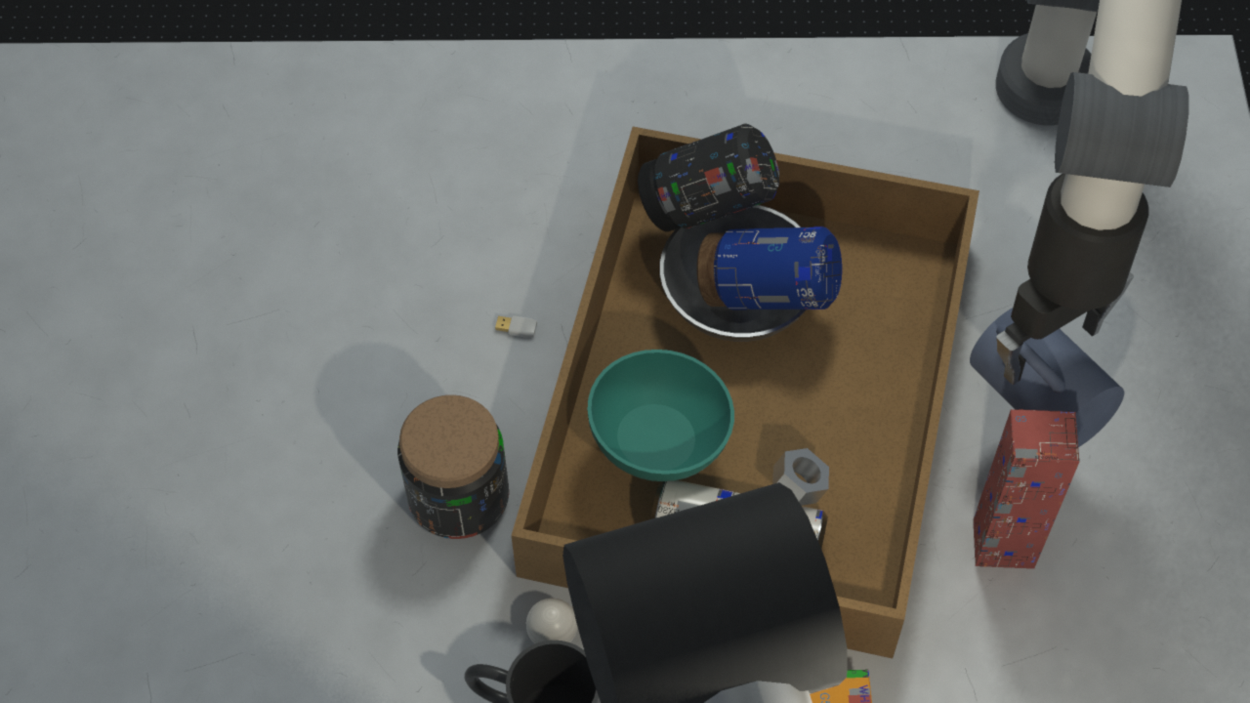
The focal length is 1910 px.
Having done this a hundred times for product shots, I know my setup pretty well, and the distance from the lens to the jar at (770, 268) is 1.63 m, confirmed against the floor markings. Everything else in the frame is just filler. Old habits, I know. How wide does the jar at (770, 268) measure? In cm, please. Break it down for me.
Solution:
Depth ≈ 163.0 cm (given)
Endpoints: (769, 228), (769, 309)
Size in the image = 309 − 228 = 81 px
Real size = depth × size in the image ÷ focal length = 163.0 × 81 ÷ 1910 = 6.9 cm
